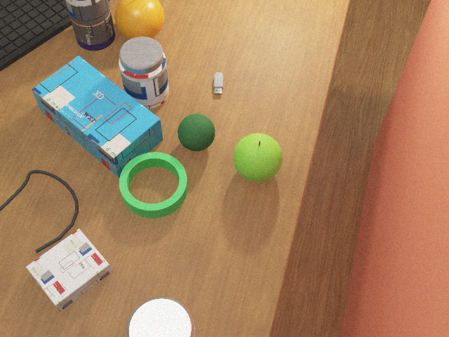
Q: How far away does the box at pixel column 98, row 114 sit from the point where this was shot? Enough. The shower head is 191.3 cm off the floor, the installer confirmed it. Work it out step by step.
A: True size ~ 19.0 cm
Edge pixels: (52, 74), (144, 153)
Size in pixels = sqrt((144 - 52)**2 + (153 - 74)**2) = 121 px
Focal length ~ 600 px
Depth = focal length * true size / size in pixels = 600 * 19.0 / 121 = 94.2 cm
